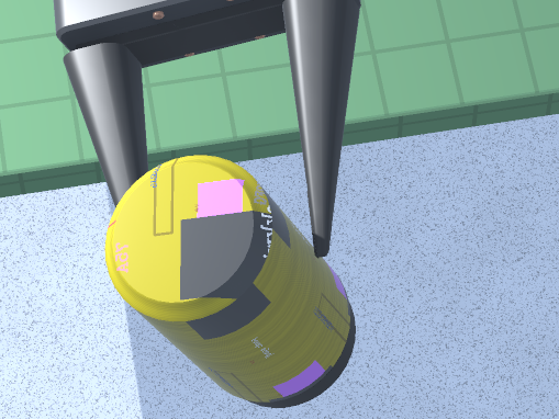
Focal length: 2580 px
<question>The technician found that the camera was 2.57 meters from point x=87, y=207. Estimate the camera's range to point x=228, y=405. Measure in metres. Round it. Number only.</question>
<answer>2.47</answer>
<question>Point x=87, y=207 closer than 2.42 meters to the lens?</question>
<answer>No.</answer>
